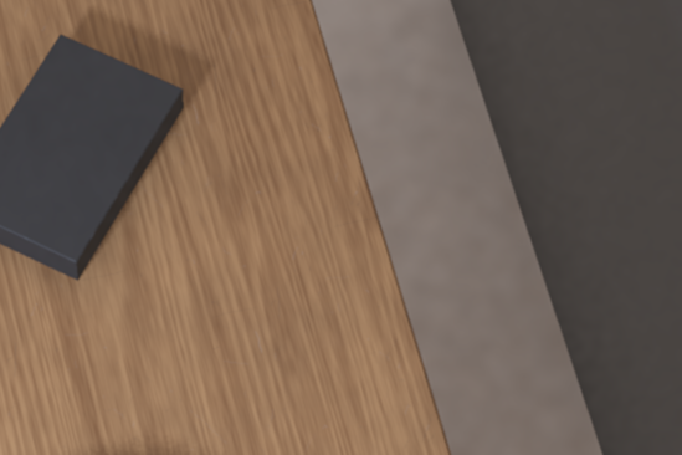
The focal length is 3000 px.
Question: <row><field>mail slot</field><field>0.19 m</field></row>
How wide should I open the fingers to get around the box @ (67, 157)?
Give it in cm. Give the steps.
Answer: Depth ≈ 189.7 cm
Endpoints: (6, 117), (130, 193)
Apparent size = sqrt((130 - 6)^2 + (193 - 117)^2) = 145 px
Physical size = depth * apparent size / focal length = 189.7 * 145 / 3000 = 9.2 cm
